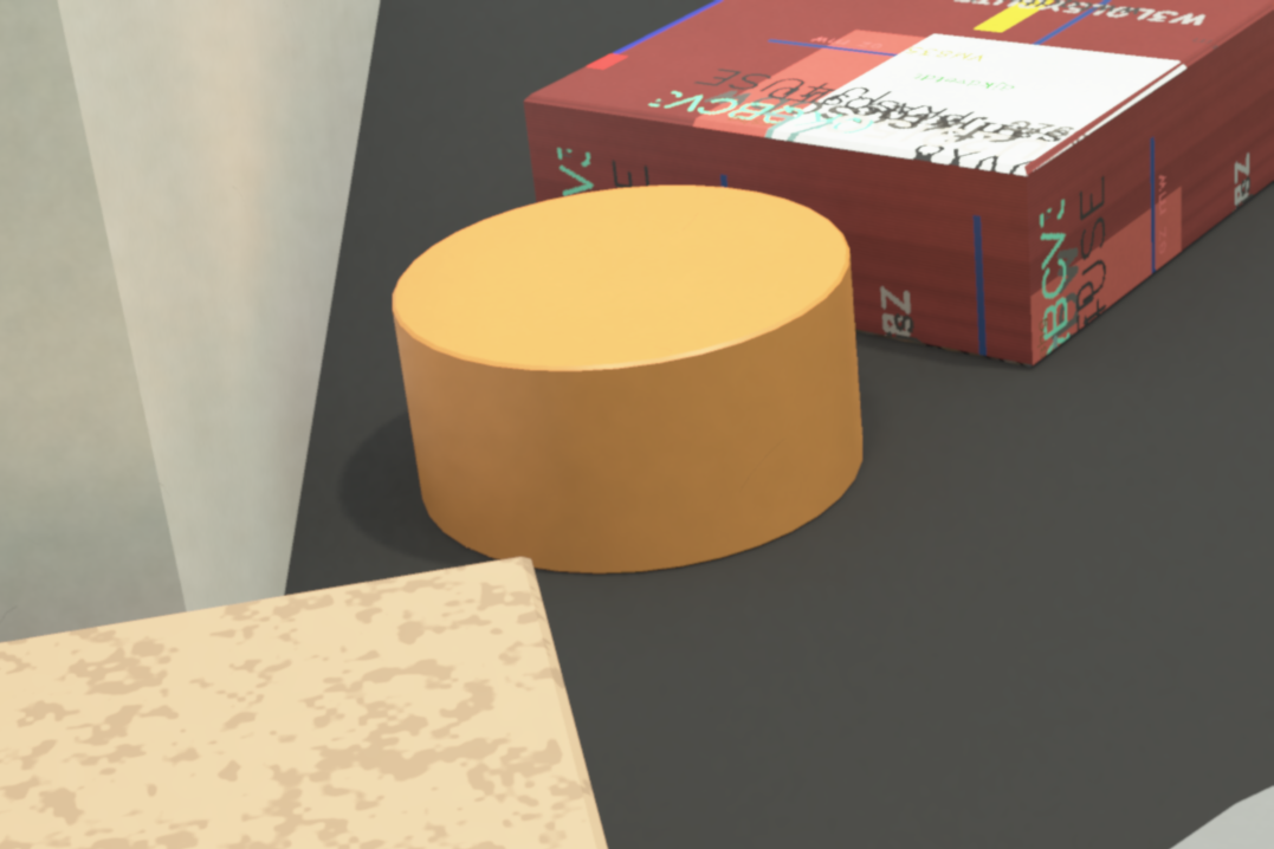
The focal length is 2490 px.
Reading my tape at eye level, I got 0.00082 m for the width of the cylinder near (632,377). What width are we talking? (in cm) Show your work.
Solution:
0.00082 m can't be right, so I'll go by the picture.
Distance ≈ 28.5 cm
Edge pixels: (408, 408), (856, 352)
Size in pixels = √((856 − 408)² + (408 − 352)²) = 451 px
Physical size = distance × size in pixels / focal length = 28.5 × 451 / 2490 = 5.2 cm
